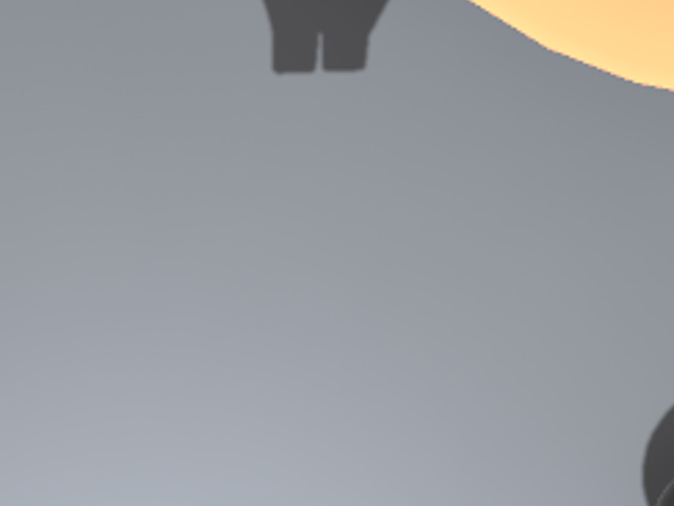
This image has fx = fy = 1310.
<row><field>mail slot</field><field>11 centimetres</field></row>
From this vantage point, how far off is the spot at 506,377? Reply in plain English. Roughly 25.9 centimetres from the viewpoint.
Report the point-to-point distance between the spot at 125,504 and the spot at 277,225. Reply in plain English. roughly 6.2 centimetres
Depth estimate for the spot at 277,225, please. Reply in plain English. 25.1 centimetres, roughly.
